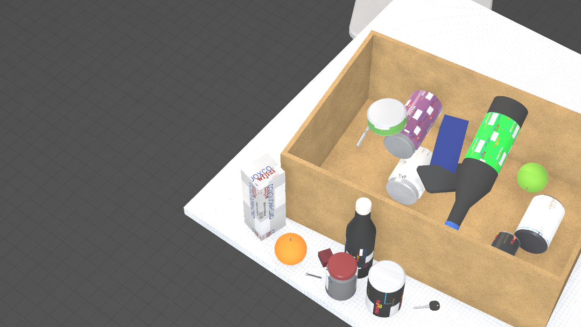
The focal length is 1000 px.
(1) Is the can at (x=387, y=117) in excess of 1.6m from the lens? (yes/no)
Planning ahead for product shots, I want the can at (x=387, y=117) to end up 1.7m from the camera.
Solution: yes
